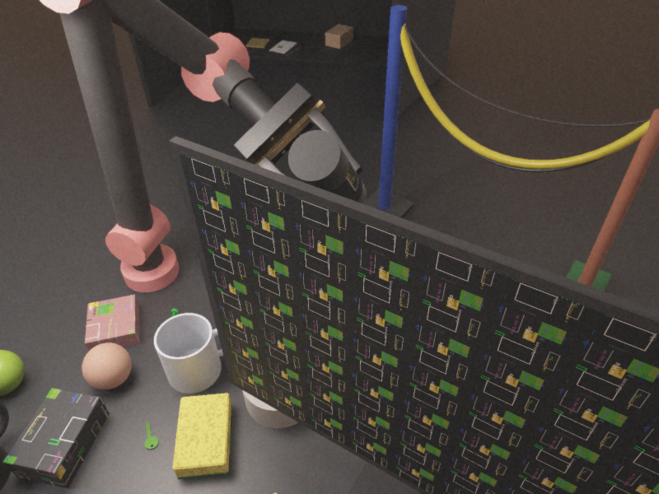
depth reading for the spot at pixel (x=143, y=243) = 86cm
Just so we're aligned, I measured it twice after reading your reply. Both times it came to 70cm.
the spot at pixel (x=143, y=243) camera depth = 70cm
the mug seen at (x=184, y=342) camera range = 67cm
